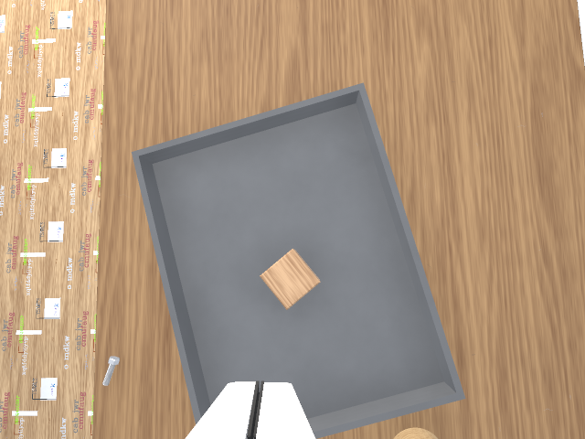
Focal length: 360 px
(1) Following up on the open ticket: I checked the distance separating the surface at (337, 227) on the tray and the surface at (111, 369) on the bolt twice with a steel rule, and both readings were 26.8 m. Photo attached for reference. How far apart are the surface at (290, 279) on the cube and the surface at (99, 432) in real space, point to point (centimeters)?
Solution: ~25.3 centimetres
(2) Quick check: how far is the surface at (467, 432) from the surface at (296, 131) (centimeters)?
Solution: I get 33.8 centimetres.
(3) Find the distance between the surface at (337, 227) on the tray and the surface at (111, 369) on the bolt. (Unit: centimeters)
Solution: That 26.8 m doesn't fit this picture. I'd estimate 26.8 centimetres.
